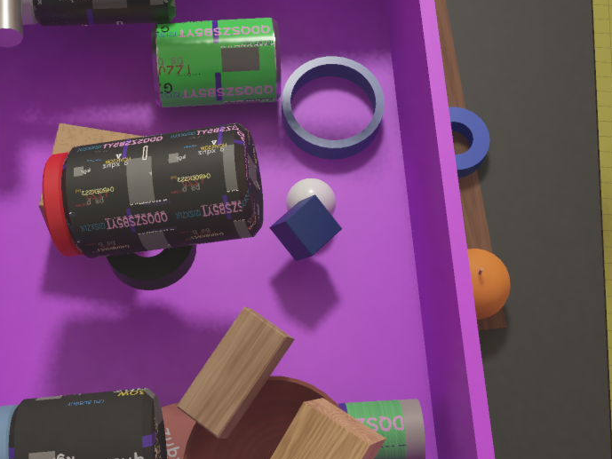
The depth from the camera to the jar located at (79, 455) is 89 centimetres.
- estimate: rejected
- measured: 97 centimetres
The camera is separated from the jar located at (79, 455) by 97 centimetres.
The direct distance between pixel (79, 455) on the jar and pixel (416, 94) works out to 43.6 centimetres.
